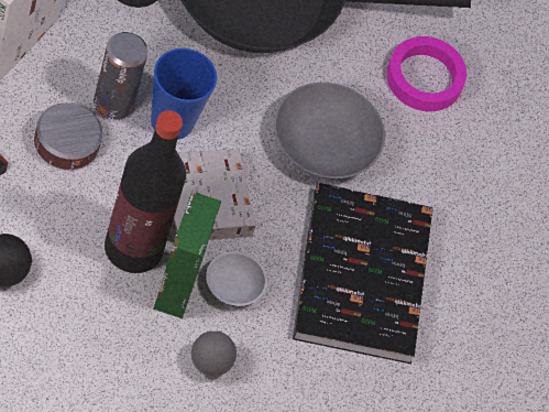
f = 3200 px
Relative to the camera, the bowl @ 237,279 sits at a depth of 13.3 feet.
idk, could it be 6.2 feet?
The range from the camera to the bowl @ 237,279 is 13.3 feet.
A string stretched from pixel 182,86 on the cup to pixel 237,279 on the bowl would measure 0.9 feet.
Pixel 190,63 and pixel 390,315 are 1.4 feet apart.
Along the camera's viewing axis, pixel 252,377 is 13.1 feet out.
